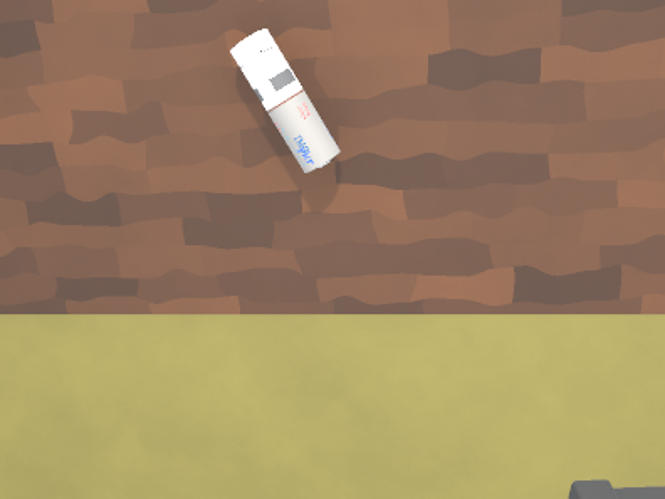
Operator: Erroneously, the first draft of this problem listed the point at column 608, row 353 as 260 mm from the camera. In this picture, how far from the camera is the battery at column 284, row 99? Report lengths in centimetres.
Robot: About 33.3cm
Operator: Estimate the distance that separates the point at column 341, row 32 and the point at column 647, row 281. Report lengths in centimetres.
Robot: About 19.8cm
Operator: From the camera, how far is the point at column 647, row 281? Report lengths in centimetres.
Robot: About 35.5cm
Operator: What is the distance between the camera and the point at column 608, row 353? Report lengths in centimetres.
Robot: About 37.1cm
